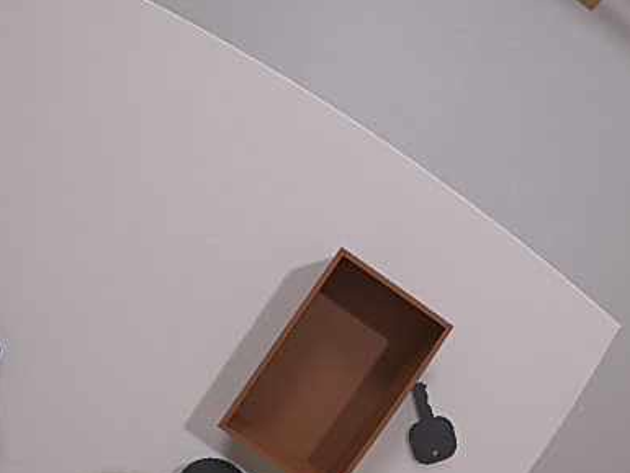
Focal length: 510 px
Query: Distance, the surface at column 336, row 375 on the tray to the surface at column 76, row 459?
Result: As the crow flies, the surface at column 336, row 375 on the tray to the surface at column 76, row 459 is 7 in.
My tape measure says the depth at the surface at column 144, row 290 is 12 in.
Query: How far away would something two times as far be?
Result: It works out to 24 in.
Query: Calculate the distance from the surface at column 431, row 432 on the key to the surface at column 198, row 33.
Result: From the surface at column 431, row 432 on the key to the surface at column 198, row 33 it is 12 in.
